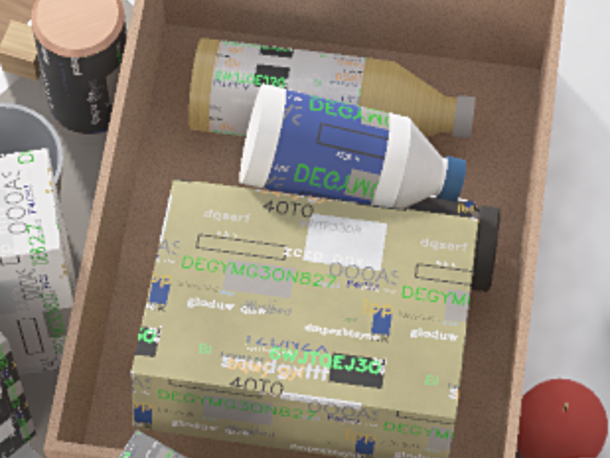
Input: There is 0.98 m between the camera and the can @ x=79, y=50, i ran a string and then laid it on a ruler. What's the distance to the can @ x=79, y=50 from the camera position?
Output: Using the given value, 0.98 m.
